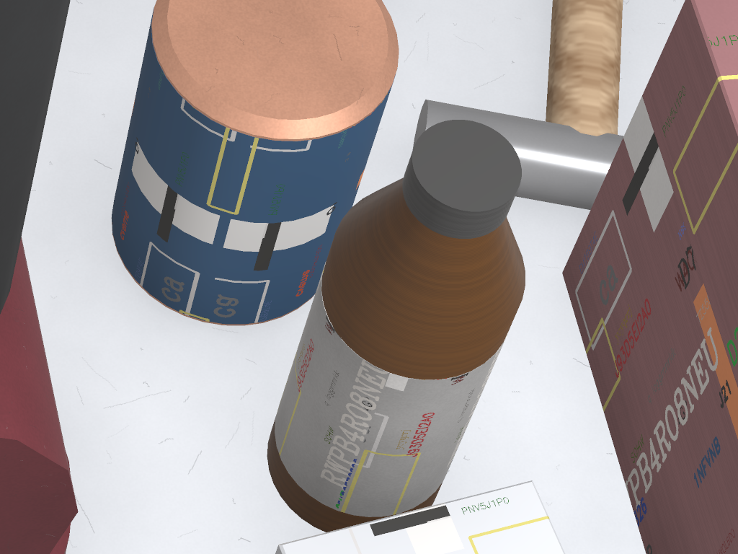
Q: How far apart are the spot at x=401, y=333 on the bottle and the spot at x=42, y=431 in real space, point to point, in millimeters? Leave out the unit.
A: 116
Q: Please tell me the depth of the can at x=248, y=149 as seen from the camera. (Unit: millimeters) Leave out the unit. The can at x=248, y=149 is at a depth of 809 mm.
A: 809
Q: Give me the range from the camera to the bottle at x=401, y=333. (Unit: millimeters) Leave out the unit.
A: 766
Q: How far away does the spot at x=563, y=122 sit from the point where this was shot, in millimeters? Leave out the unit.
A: 931
